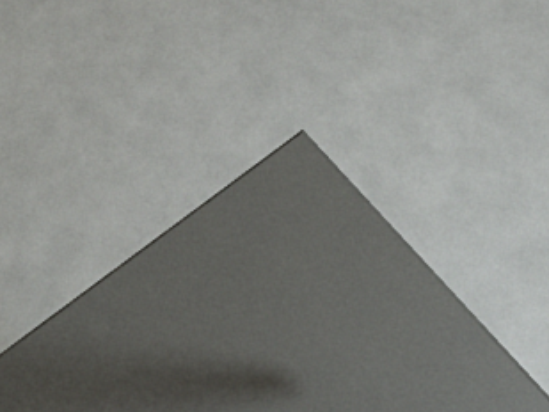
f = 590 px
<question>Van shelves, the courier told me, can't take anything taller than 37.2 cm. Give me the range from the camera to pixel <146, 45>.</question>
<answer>roughly 111.4 cm</answer>
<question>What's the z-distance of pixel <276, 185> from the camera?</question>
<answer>roughly 22.4 cm</answer>
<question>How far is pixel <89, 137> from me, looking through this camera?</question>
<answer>roughly 104.9 cm</answer>
